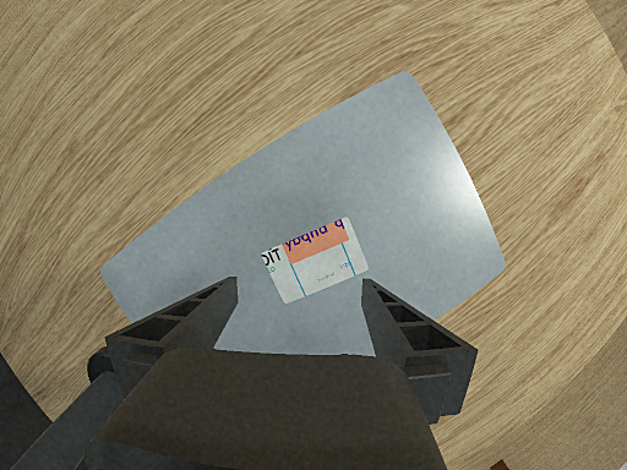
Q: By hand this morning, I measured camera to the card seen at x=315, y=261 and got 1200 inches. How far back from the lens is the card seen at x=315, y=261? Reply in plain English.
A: I think there's been a mix-up: it looks like 10.8 inches, not 1200 inches.
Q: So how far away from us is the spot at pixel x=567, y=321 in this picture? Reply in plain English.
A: 11.7 inches from the camera.
